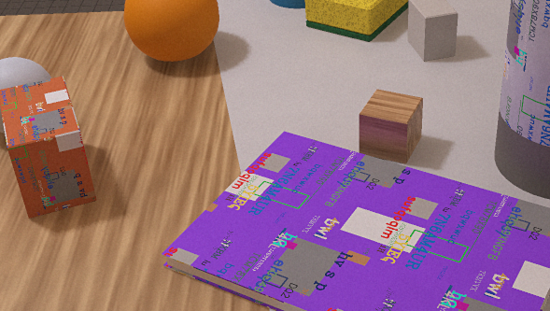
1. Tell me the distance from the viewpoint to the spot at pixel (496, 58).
26.4 in.
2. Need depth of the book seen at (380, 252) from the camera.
18.9 in.
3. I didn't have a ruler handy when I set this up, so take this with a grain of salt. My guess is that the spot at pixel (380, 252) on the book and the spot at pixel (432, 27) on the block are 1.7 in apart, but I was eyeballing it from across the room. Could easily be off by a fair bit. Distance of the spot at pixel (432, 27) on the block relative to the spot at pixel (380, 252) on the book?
9.7 in.
